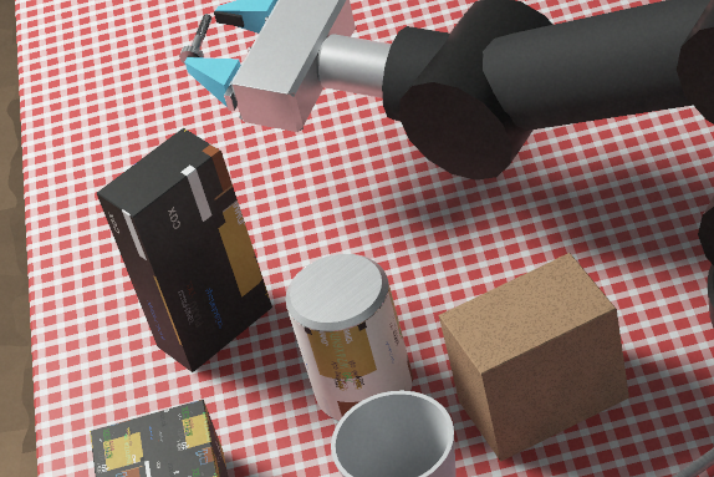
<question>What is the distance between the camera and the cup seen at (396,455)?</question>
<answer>about 4.2 ft</answer>
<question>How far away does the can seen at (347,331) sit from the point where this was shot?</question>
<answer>about 4.3 ft</answer>
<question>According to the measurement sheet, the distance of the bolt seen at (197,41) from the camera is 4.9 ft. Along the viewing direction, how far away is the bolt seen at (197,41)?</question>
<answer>4.9 ft</answer>
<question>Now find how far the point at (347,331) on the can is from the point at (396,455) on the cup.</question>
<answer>about 0.3 ft</answer>
